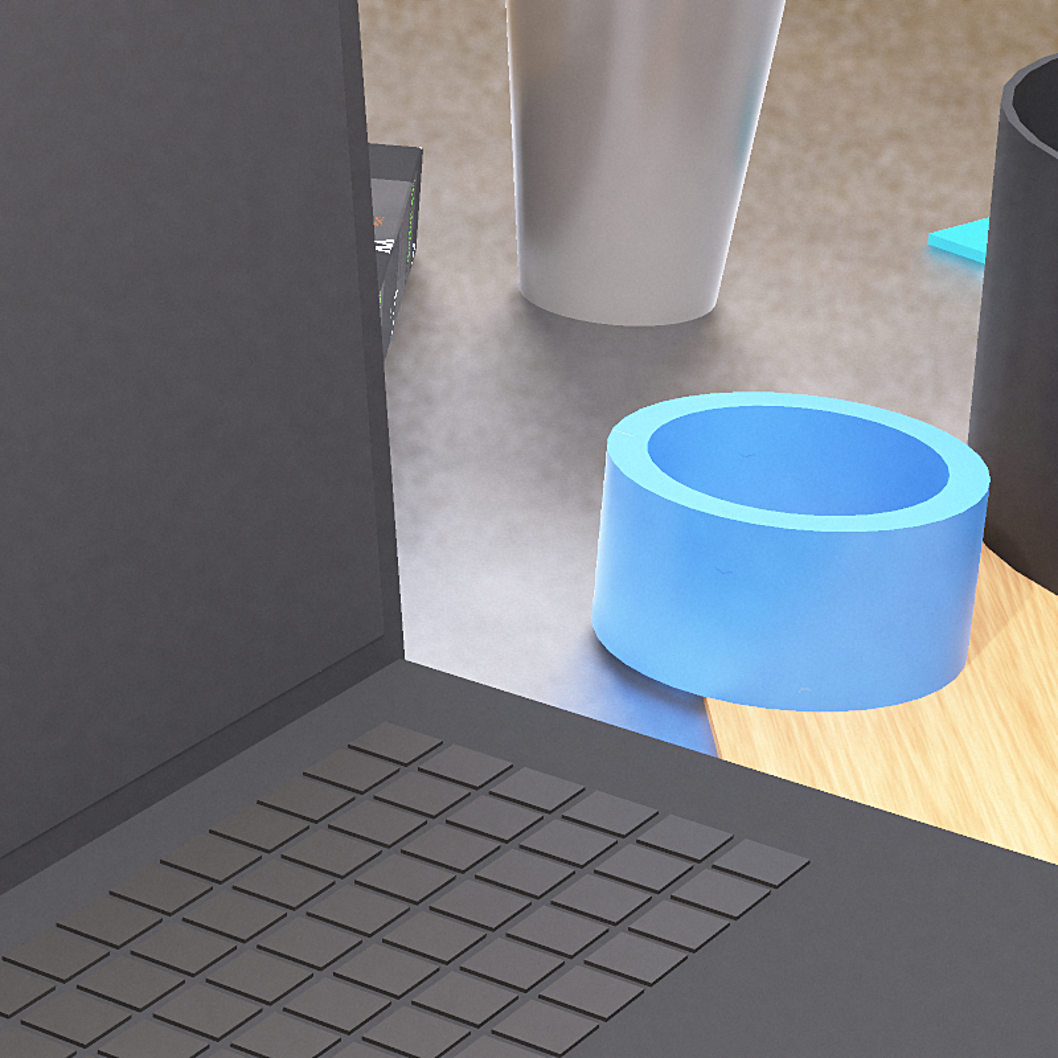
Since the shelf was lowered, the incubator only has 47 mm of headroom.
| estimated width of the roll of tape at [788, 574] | 94 mm. |
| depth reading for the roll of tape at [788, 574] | 1003 mm. |
